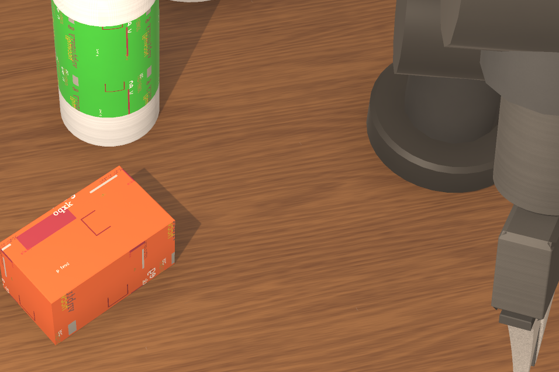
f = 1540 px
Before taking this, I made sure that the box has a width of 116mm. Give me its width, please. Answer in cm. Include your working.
Real size = 11.6 cm (as stated)
There's nothing to calculate: the width is 11.6 cm.
